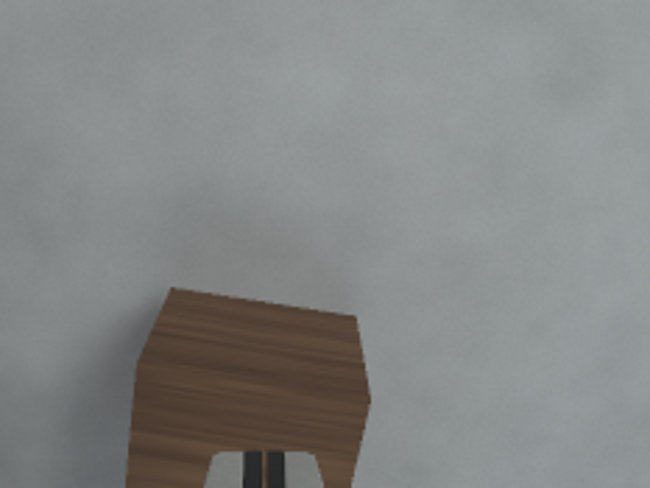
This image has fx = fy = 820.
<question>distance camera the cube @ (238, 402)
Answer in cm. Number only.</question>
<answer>17.7</answer>
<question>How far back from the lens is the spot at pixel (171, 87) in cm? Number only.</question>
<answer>20.9</answer>
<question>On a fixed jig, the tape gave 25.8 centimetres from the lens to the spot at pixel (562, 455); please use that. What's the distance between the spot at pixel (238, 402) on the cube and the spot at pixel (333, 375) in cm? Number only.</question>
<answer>2.5</answer>
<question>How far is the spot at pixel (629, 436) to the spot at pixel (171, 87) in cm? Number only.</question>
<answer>18.3</answer>
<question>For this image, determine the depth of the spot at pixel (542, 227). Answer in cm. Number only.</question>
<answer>23.7</answer>
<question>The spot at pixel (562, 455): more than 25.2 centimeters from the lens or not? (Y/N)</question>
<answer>Y.</answer>
